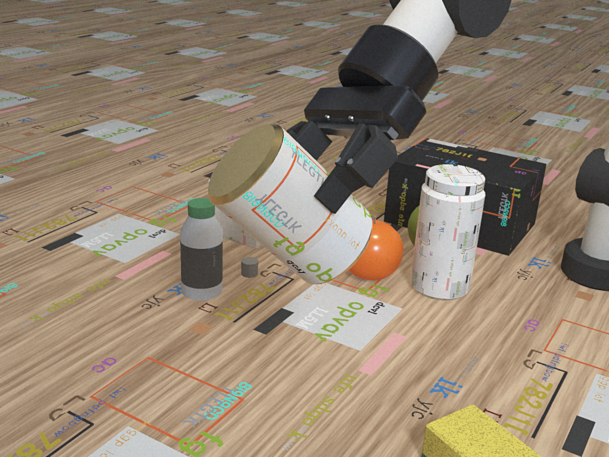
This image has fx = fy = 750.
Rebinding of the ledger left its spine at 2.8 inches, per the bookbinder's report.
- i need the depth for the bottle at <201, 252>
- 32.7 inches
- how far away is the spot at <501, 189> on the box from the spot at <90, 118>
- 33.6 inches
